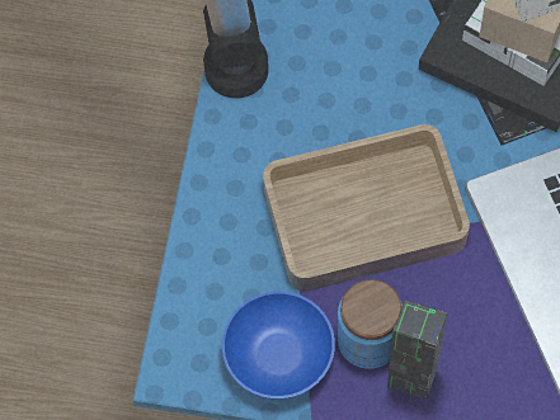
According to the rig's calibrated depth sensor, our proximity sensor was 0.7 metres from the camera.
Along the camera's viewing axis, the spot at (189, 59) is 3.19 metres out.
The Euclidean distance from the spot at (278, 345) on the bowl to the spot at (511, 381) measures 0.27 metres.
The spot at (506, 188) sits 2.07 metres from the camera.
